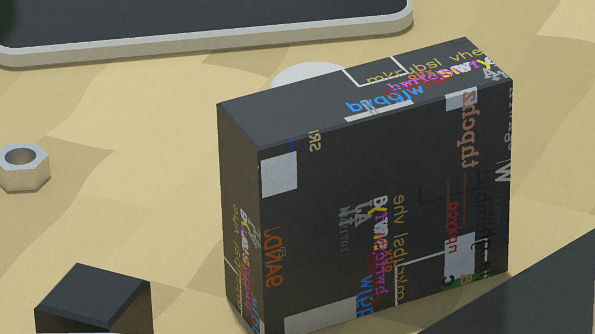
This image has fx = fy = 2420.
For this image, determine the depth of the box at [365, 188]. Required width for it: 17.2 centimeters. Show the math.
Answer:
Actual size ≈ 8.9 cm
Endpoints: (222, 229), (510, 152)
Size in the image = √((510 − 222)² + (229 − 152)²) = 298 px
Distance from the camera = focal length × actual size / size in the image = 2420 × 8.9 / 298 = 72.3 cm
